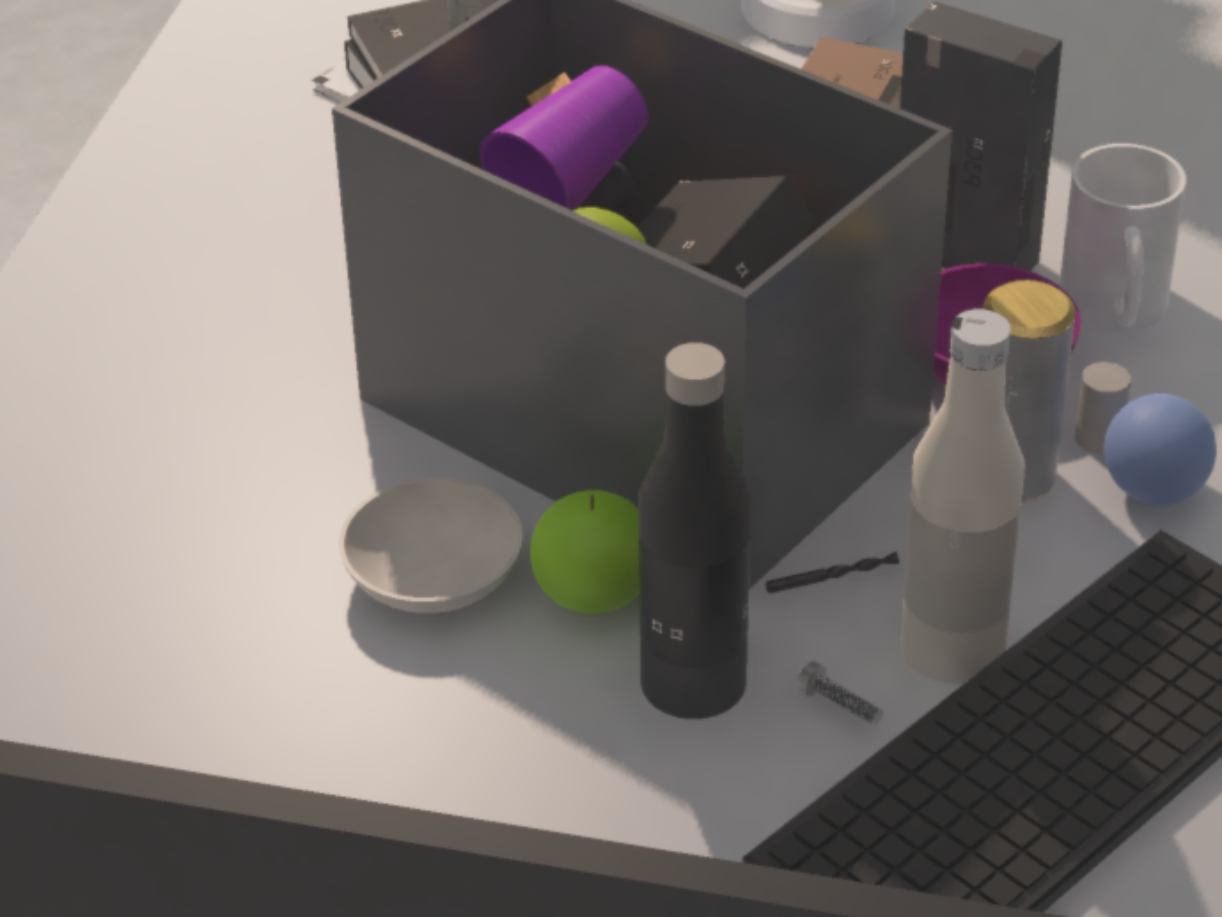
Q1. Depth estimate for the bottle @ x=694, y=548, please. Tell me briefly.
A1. The camera is 1.44 m from the bottle @ x=694, y=548.

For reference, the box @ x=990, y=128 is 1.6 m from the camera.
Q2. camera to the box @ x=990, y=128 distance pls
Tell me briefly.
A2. Depth: 1.6 m.

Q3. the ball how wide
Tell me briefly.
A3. 0.06 m

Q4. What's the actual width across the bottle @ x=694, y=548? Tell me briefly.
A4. 0.05 m wide.

